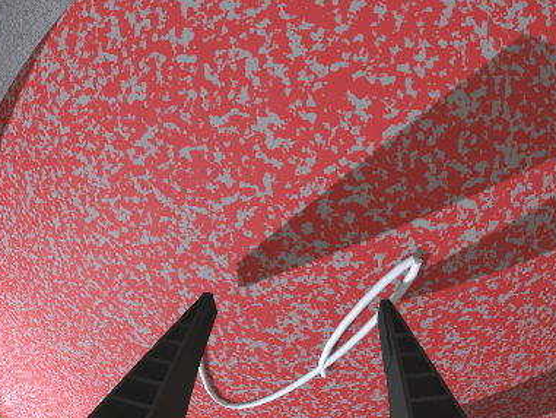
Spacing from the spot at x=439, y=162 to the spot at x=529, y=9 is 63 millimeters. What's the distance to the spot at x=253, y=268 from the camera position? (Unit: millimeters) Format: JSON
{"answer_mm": 127}
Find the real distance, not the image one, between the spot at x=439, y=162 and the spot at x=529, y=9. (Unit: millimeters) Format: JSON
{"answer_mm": 63}
